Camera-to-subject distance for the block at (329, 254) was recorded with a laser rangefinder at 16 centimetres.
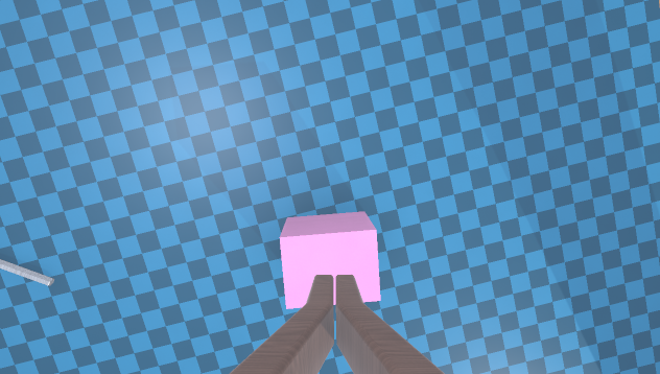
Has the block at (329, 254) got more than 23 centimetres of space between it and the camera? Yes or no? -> no
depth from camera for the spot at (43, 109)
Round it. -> about 19 centimetres
